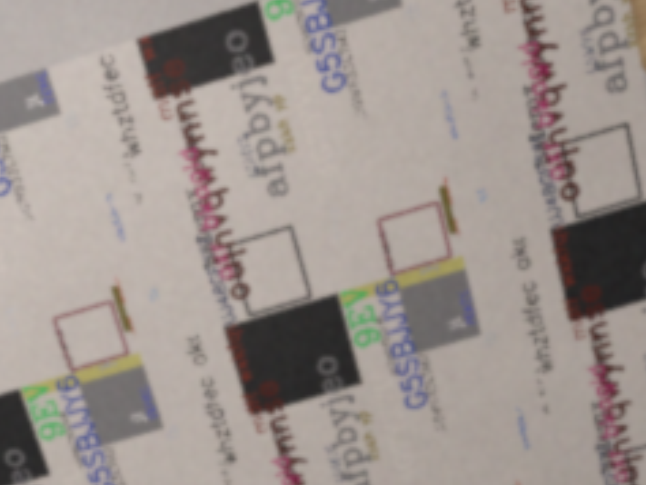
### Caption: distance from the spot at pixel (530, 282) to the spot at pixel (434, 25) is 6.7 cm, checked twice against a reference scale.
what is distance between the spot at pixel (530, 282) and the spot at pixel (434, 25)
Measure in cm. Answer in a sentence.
The stated value is 6.7 cm.

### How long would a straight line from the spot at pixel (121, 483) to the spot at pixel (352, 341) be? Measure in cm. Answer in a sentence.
It comes to 6.9 cm.

